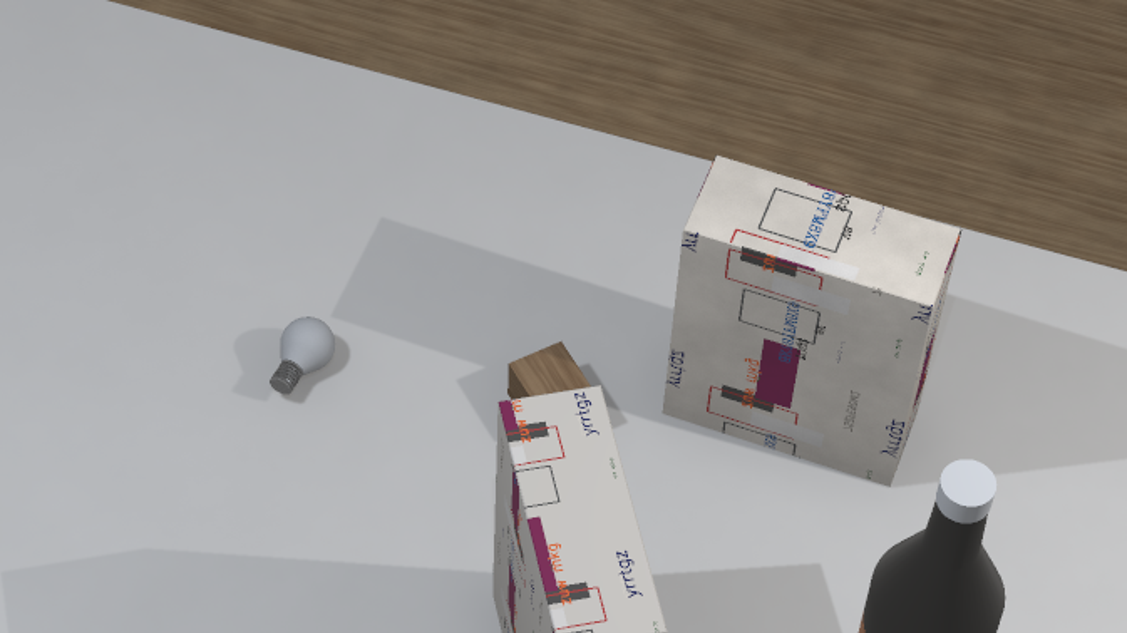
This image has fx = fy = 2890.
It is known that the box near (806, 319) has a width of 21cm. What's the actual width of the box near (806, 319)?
21cm.
